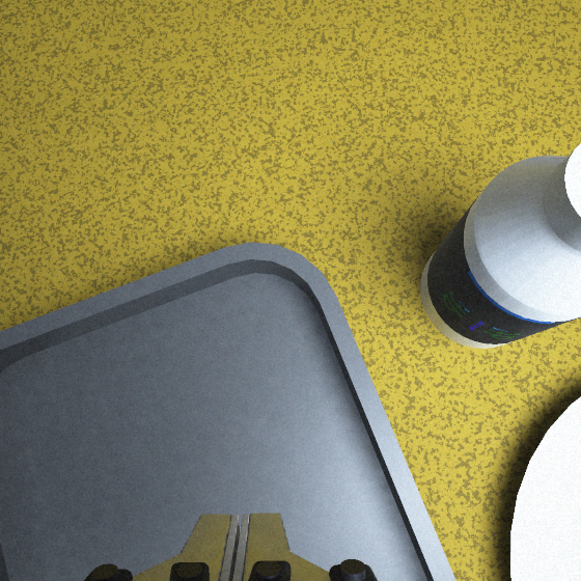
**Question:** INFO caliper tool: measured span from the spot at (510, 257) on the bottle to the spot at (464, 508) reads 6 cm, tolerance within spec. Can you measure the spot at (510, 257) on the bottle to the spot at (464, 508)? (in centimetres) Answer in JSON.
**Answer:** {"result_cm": 6}

